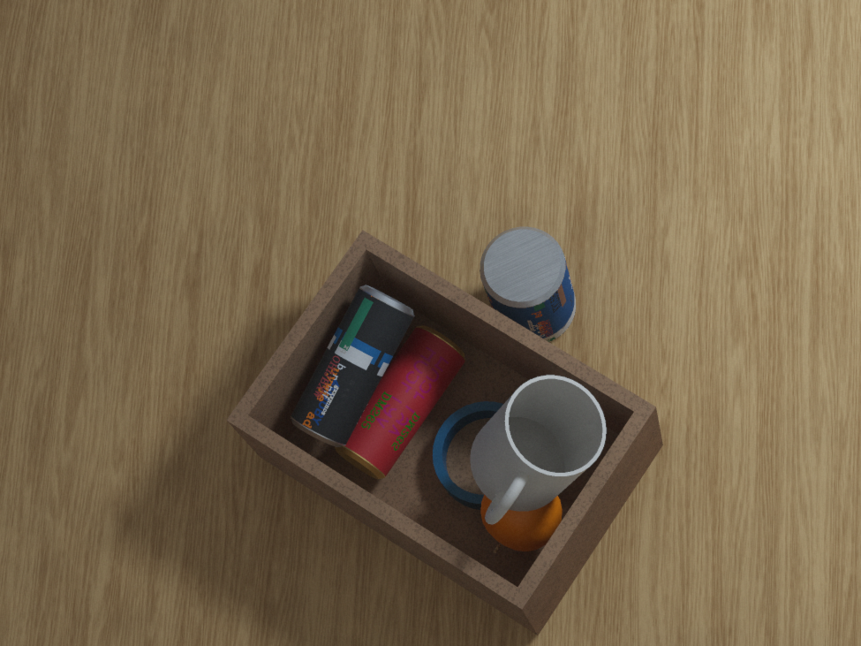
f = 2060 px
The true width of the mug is 0.08 metres.
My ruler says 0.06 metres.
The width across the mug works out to 0.06 metres.
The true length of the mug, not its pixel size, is 0.09 metres.
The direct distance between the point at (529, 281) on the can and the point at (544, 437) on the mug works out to 0.1 metres.
